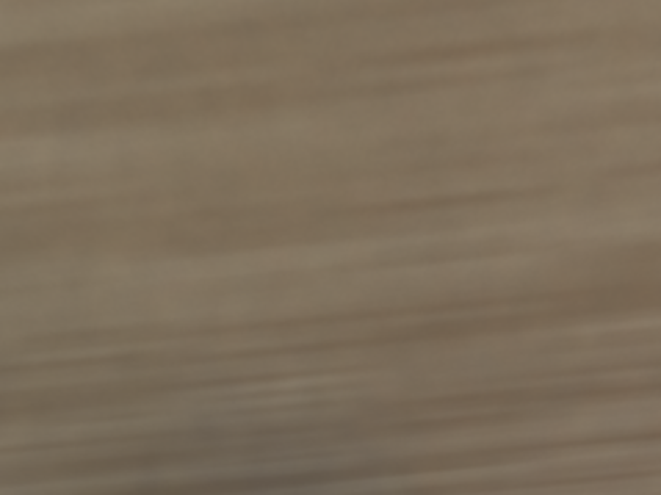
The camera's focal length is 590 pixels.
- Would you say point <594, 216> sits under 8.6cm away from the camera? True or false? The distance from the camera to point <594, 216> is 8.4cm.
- True.
